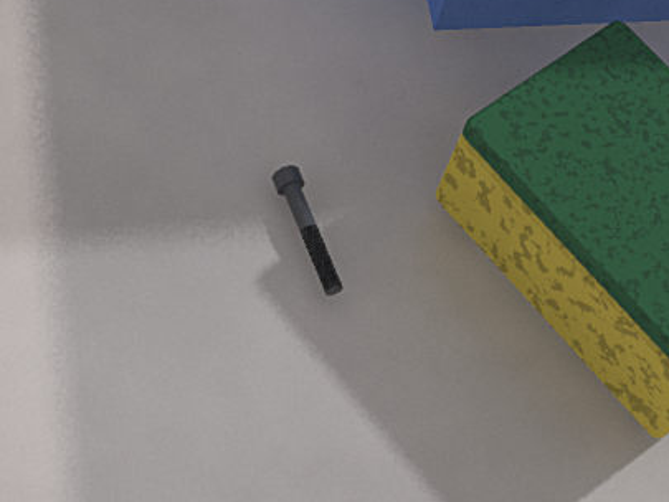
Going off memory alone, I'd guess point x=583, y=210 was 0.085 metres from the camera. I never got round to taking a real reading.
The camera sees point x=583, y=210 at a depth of 0.376 metres.
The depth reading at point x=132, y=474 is 0.369 metres.
